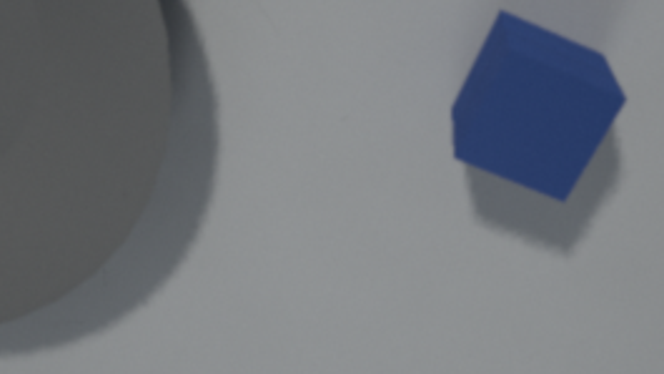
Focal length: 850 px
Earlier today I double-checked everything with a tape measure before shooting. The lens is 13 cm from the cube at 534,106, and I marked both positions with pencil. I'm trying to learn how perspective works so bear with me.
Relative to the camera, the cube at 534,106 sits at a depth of 13 cm.
